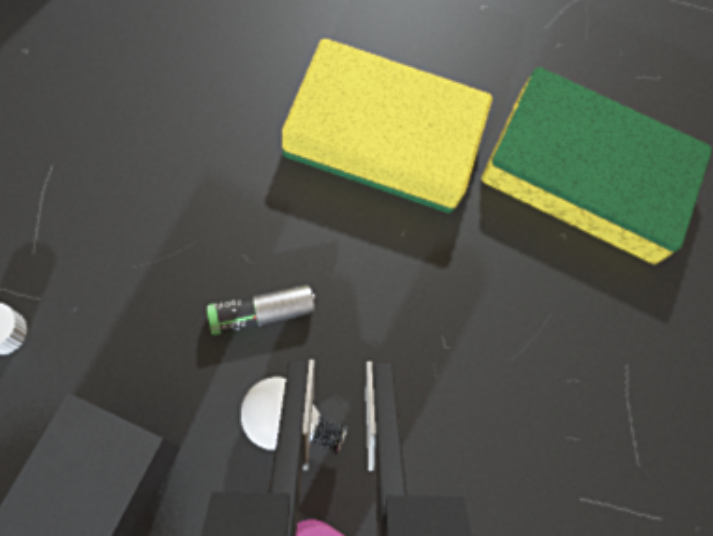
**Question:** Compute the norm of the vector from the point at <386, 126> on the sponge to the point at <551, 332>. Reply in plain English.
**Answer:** About 13.5 centimetres, straight-line.

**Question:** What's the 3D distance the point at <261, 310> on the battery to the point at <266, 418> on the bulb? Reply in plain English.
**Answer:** Roughly 5.4 centimetres.

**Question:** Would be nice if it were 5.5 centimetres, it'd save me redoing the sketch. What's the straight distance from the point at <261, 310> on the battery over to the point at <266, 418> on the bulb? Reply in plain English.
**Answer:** They're about 5.4 centimetres apart.

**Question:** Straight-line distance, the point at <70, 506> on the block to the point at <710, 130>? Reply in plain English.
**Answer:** Estimated: 38.5 centimetres.

